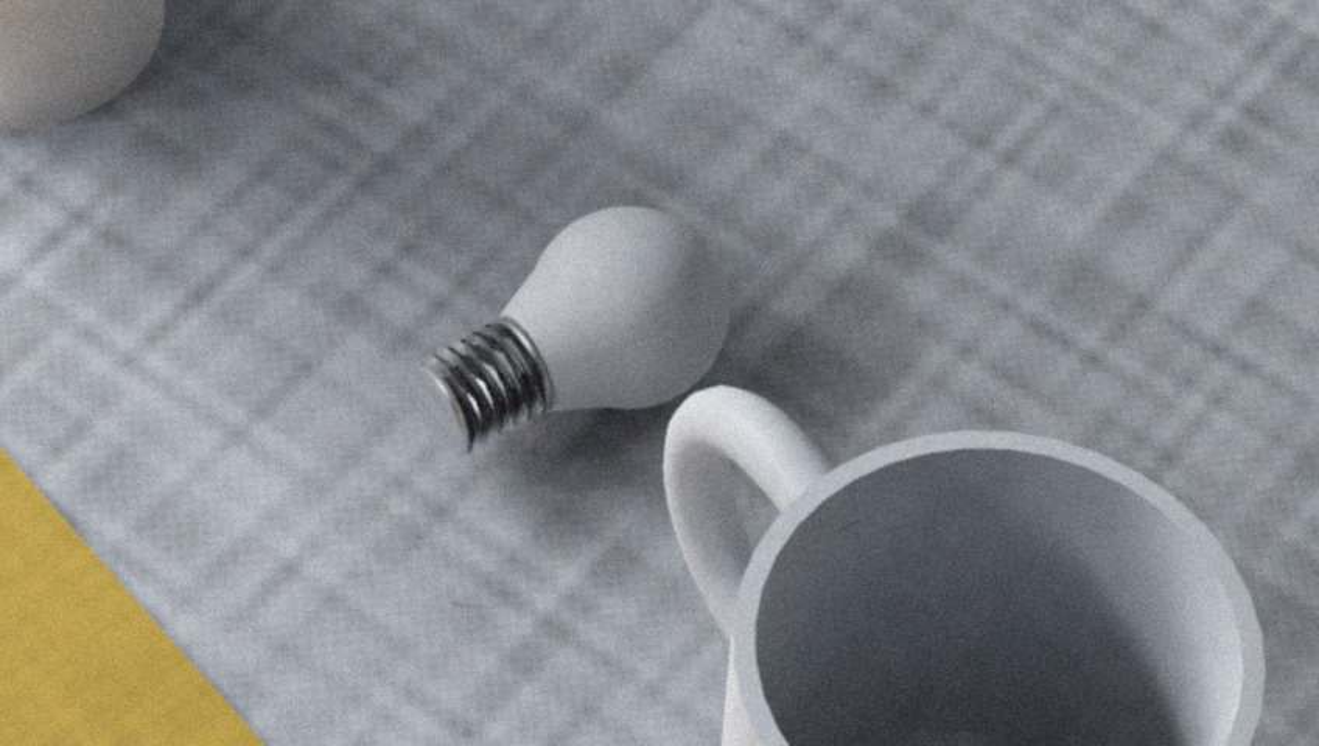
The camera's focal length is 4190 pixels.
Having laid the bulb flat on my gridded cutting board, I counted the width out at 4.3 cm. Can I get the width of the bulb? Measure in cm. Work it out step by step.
Physical size = 4.3 cm (from the question)
No estimate is needed, so the answer is 4.3 cm.
